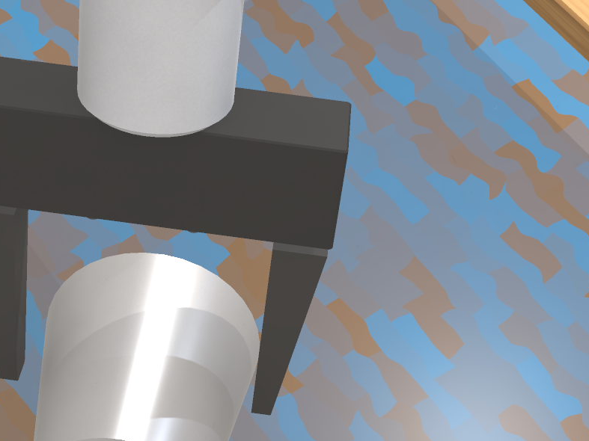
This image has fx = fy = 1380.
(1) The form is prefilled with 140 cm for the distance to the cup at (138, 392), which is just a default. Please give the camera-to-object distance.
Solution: 49 cm.
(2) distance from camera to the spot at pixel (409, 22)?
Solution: 186.8 cm.
